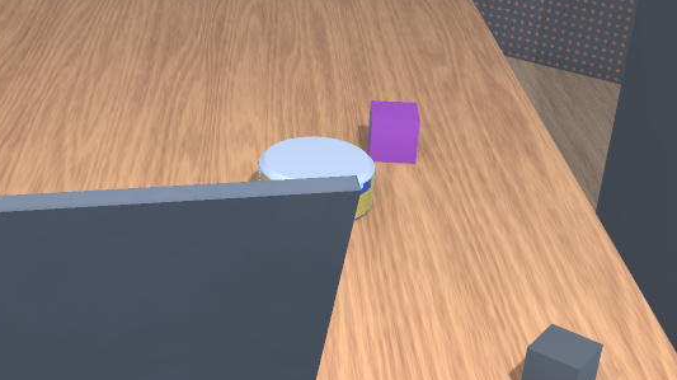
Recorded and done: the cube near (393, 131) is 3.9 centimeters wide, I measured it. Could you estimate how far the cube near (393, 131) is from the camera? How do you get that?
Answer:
True span: about 3.9 cm (as stated)
Opposite edges: (369, 130), (418, 133)
Apparent span = sqrt((418 - 369)^2 + (133 - 130)^2) = 49 px
Focal length: about 1060 px
Distance = focal length * true span / apparent span = 1060 * 3.9 / 49 = 84.4 cm
